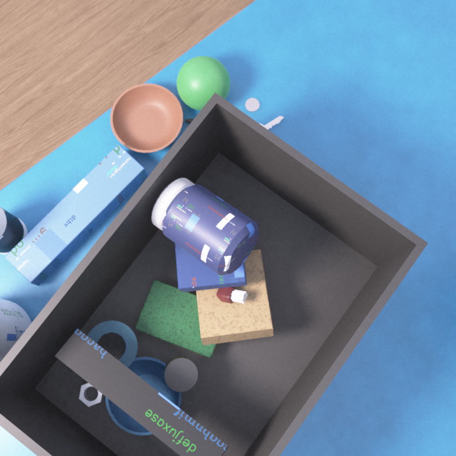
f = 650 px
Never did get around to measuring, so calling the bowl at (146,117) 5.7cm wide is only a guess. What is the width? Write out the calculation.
Distance from the camera ≈ 81.0 cm
Edge pixels: (110, 118), (182, 118)
Size in the image = 182 − 110 = 72 px
Real size = distance from the camera × size in the image ÷ focal length = 81.0 × 72 ÷ 650 = 9.0 cm
